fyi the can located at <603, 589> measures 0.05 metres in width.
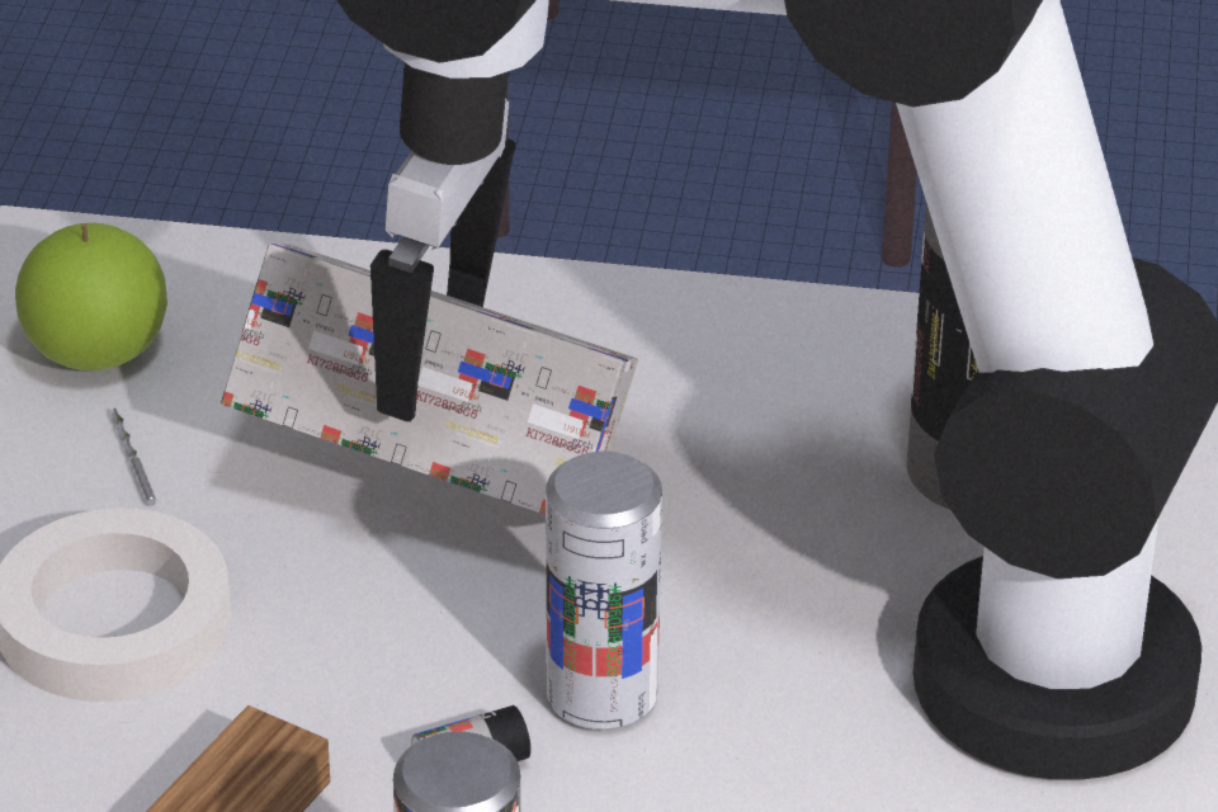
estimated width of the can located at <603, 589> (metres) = 0.05
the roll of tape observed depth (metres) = 1.68
